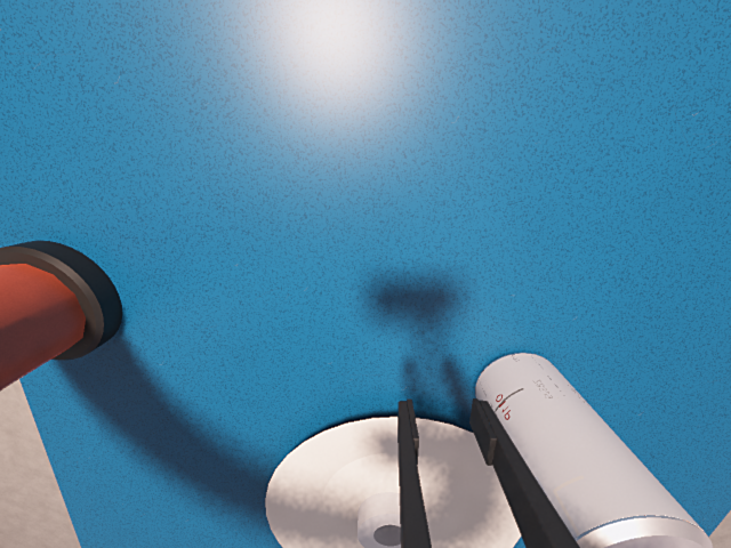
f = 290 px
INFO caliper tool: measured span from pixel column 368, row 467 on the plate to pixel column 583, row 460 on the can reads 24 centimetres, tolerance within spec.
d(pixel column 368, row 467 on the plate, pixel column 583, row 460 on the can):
24 centimetres
